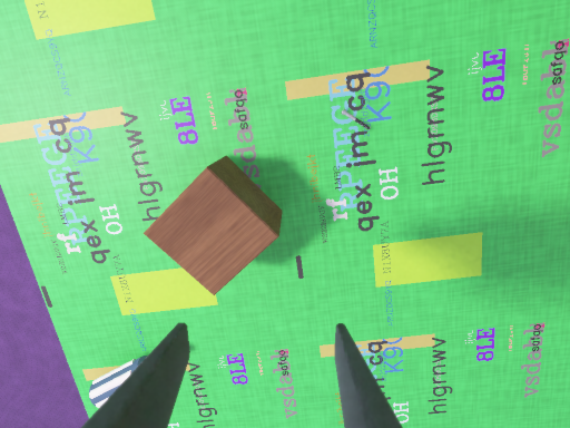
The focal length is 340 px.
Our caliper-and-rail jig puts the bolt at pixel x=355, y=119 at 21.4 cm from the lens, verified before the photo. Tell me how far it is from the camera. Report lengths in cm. 21.4 cm.
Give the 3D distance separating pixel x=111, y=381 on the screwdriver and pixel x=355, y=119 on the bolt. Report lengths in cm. 26.2 cm.
